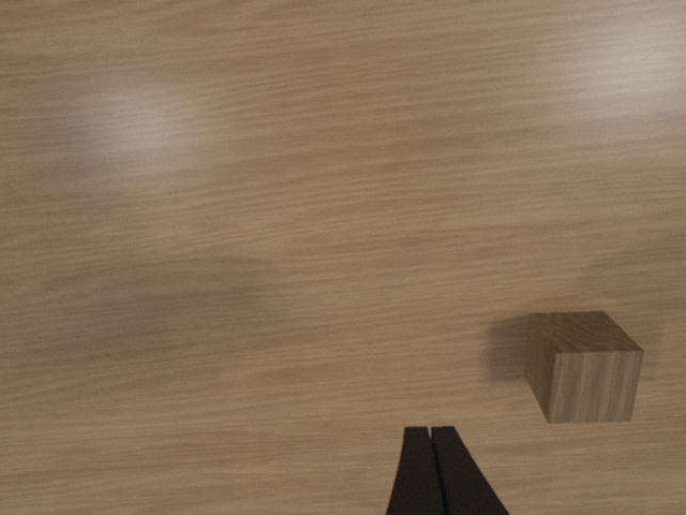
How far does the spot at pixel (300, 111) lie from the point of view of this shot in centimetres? 22.3 centimeters.
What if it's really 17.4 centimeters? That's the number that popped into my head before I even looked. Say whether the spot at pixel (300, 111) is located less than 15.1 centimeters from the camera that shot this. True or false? False.
